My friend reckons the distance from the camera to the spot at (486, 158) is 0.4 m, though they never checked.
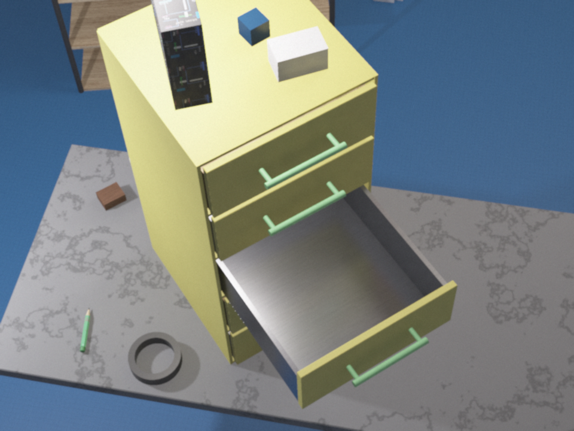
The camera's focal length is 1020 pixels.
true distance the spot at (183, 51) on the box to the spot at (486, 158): 1.7 m
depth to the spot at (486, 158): 3 m
